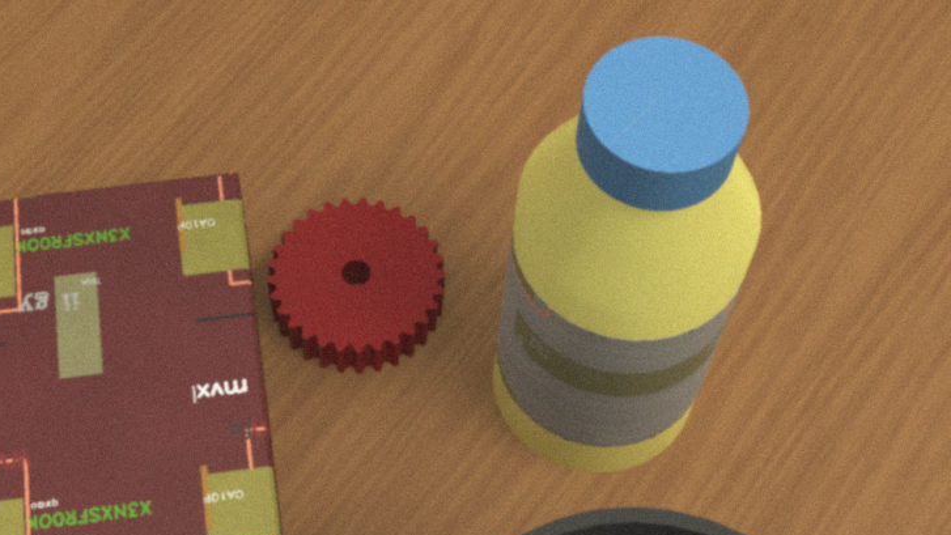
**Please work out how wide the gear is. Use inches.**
1.7

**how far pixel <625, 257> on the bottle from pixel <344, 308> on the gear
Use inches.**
4

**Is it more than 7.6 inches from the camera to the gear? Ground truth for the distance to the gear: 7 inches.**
no

